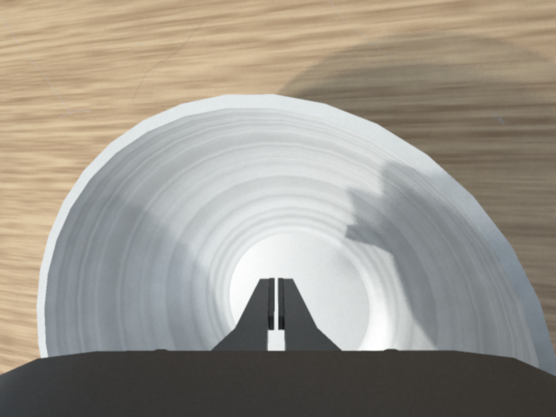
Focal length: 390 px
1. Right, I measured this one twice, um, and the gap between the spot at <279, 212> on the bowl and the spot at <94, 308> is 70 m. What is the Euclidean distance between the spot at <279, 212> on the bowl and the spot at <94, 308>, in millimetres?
I think there's been a mix-up: it looks like 70 millimetres, not 70 m.
